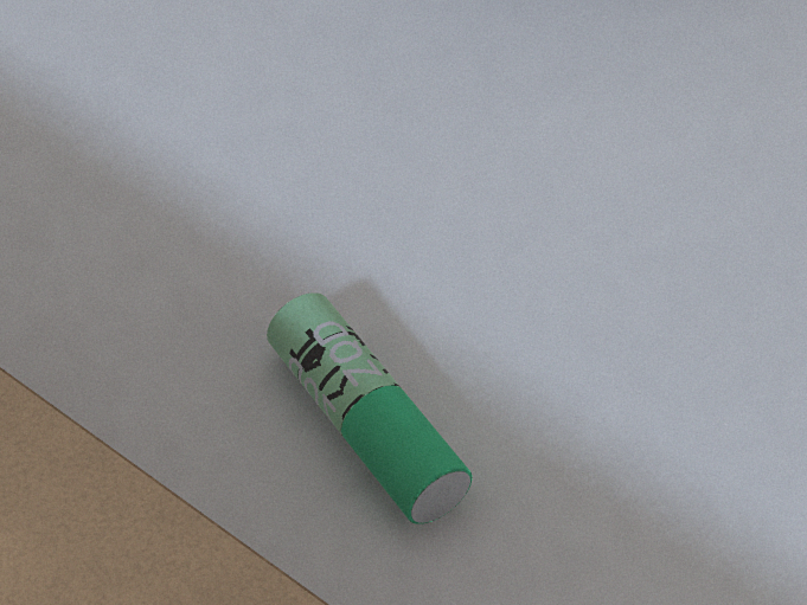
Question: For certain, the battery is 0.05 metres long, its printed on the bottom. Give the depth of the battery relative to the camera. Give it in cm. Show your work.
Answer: Real size = 5.0 cm (your figure)
Edge pixels: (286, 304), (451, 510)
Size in pixels = √((451 - 286)² + (510 - 304)²) = 264 px
Focal length ≈ 1910 px
Distance from the camera = focal length · real size / size in pixels = 1910 · 5.0 / 264 = 36.2 cm
